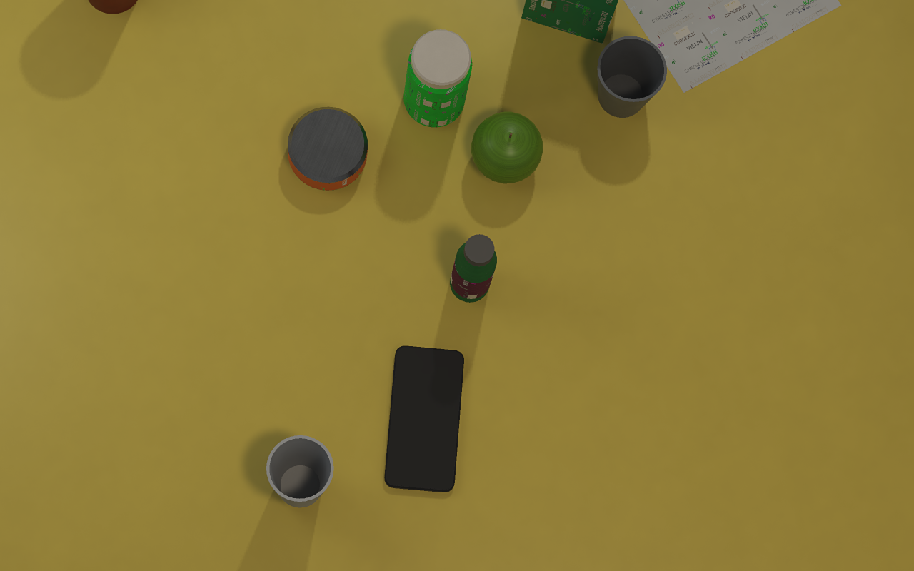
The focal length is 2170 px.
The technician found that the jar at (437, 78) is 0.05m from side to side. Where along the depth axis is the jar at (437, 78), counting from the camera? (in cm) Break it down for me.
True size = 5.0 cm (from the question)
Edges: (406, 73), (468, 83)
Size in pixels = √((468 − 406)² + (83 − 73)²) = 63 px
Depth = focal length × true size ÷ size in pixels = 2170 × 5.0 ÷ 63 = 172.2 cm
